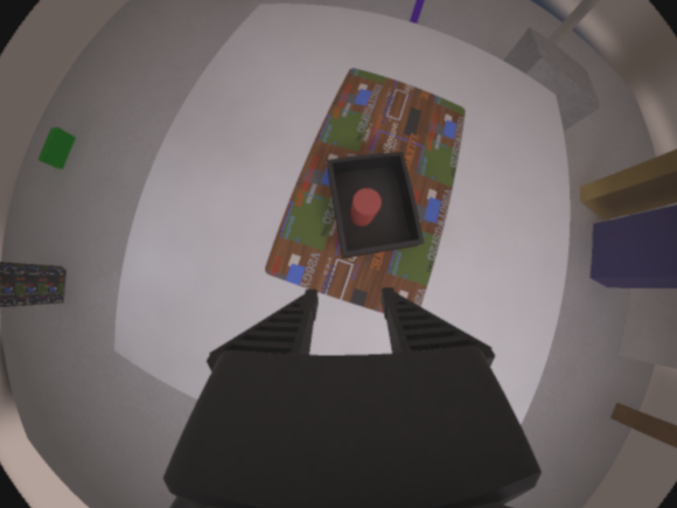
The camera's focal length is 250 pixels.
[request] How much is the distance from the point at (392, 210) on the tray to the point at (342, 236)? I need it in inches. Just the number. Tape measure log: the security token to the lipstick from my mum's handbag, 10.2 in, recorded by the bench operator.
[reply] 3.5
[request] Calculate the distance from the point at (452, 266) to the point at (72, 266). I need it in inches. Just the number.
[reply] 86.3
